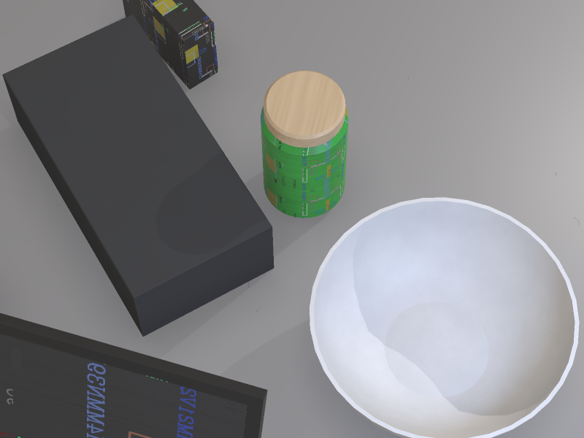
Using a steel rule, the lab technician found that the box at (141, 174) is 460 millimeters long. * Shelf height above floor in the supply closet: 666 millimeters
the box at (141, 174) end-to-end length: 460 millimeters
